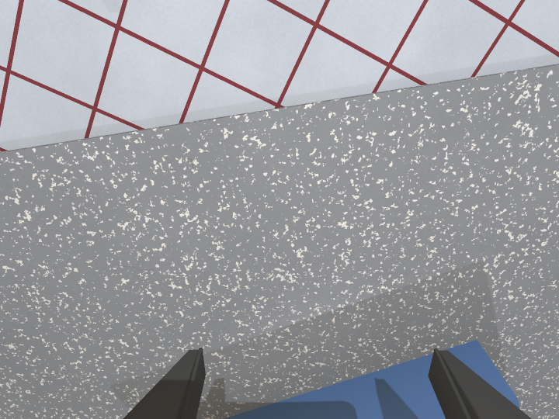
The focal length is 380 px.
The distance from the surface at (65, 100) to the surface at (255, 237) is 8.9 cm.
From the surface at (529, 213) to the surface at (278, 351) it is 13.2 cm.
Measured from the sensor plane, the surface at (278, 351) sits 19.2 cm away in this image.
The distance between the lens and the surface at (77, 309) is 17.7 cm.
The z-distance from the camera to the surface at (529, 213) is 16.4 cm.
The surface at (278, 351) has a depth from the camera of 19.2 cm.
